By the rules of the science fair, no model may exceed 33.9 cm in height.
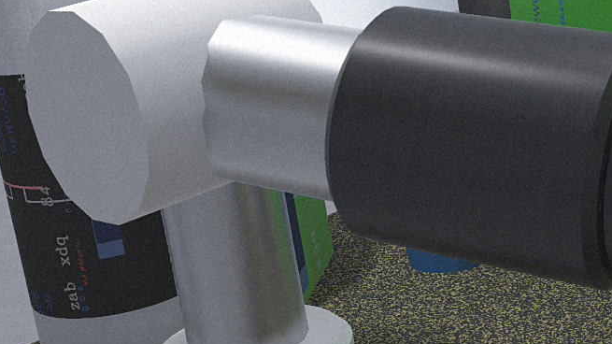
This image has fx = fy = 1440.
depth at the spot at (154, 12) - 41.9 cm
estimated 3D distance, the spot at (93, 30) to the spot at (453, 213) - 11.6 cm
